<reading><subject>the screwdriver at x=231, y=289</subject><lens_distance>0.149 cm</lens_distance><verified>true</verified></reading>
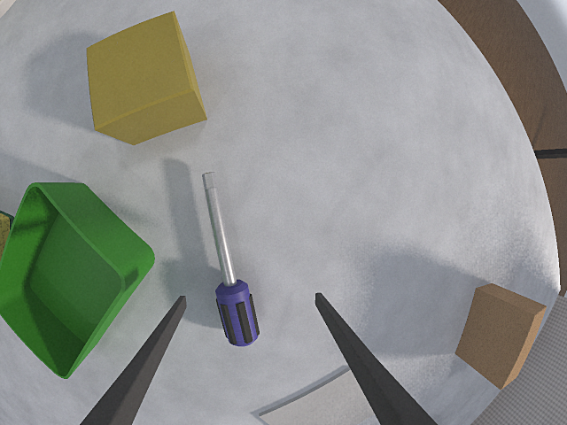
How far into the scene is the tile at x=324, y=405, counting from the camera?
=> 0.194 m.
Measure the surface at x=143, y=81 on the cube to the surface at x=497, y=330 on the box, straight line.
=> 0.359 m.
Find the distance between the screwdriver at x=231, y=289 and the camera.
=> About 0.149 m, going by the photo. Is 0.149 cm a typo?
